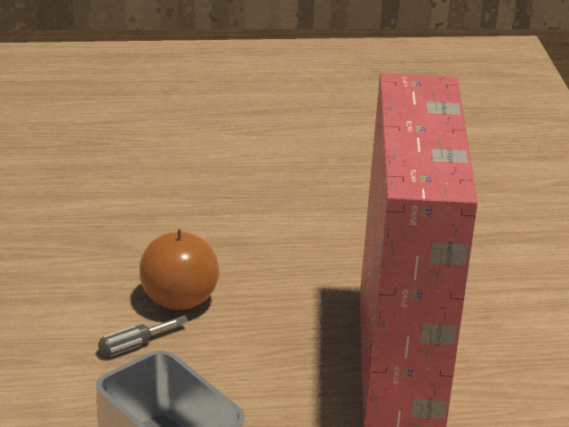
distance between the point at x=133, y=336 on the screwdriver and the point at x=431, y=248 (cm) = 28.1
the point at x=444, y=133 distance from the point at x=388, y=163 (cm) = 6.2
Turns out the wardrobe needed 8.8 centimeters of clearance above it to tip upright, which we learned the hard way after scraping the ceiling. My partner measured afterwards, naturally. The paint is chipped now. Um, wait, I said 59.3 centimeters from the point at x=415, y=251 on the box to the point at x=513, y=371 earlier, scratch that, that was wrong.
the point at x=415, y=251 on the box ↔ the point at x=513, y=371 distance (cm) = 21.4
